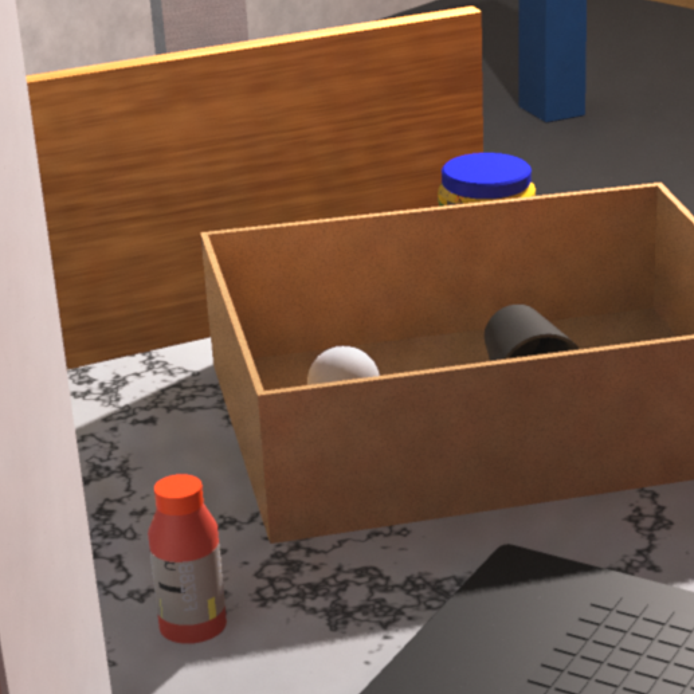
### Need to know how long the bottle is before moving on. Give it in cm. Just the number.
11.3

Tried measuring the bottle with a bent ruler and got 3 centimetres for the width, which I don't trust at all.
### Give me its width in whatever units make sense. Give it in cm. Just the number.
4.3

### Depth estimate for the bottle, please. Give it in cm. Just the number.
119.4

